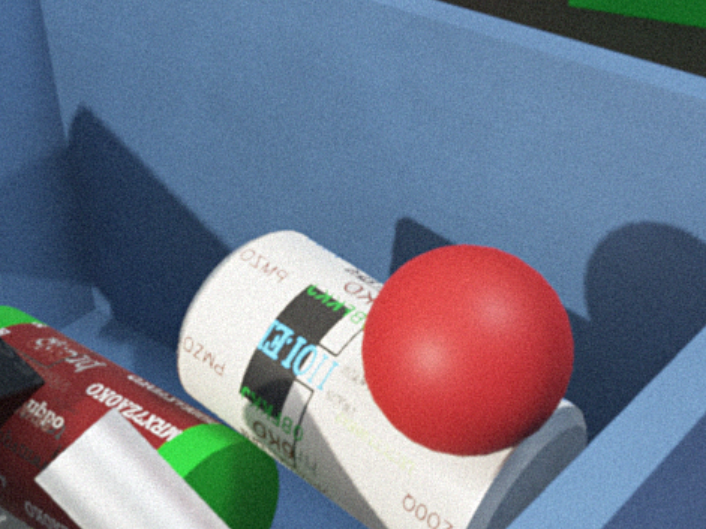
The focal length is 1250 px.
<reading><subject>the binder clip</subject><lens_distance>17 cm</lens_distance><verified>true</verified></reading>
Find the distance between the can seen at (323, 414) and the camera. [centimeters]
Maybe 37.2 cm.
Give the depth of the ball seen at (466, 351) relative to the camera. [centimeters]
The ball seen at (466, 351) sits about 30.7 cm away.
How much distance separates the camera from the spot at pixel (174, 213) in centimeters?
About 57.7 cm from the camera.
